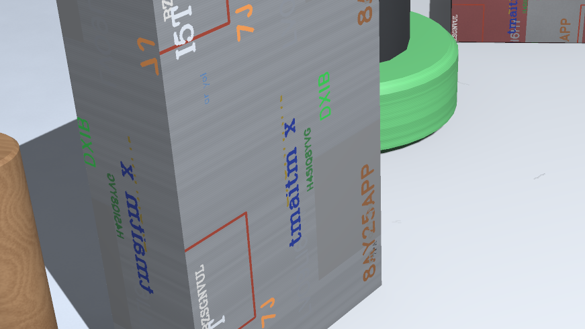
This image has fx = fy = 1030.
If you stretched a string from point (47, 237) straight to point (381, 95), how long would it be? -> 6 in.
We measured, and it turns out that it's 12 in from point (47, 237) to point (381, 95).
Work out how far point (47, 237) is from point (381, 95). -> 12 in.
